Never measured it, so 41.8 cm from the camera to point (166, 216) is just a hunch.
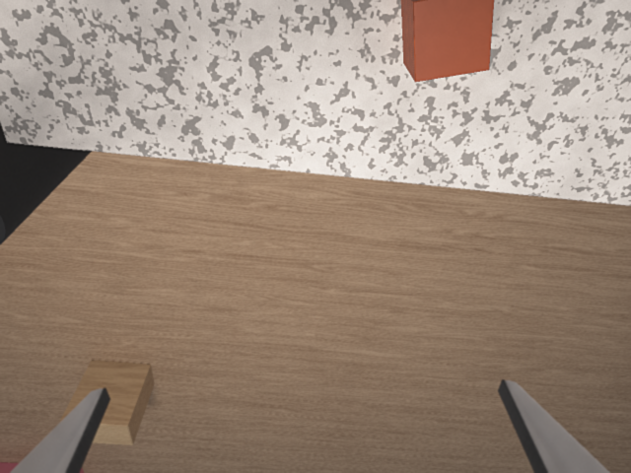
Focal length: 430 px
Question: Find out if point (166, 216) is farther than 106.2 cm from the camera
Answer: yes

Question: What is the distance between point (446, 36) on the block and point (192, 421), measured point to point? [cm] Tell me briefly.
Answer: Looks like 245.2 cm.

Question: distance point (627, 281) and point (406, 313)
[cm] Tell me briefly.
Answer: Just about 87.9 cm.

